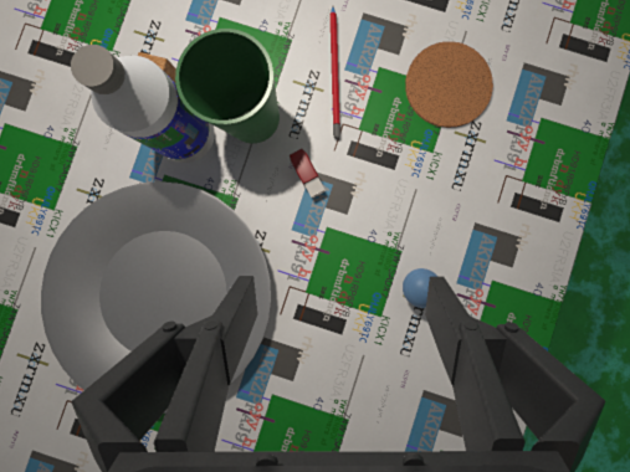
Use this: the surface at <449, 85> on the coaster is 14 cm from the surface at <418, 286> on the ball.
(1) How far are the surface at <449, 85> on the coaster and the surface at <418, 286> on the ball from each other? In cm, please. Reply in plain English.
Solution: It's 14 centimetres.
